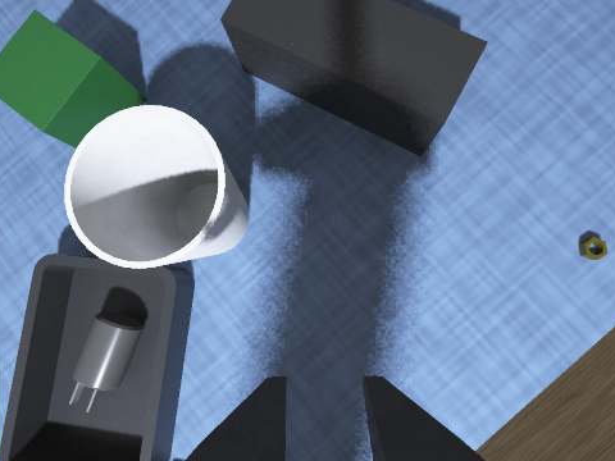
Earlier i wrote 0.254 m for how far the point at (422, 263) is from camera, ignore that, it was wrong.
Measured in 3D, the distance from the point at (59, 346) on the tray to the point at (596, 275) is 0.368 m.
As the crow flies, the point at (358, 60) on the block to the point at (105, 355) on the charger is 0.235 m.
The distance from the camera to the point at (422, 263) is 0.257 m.
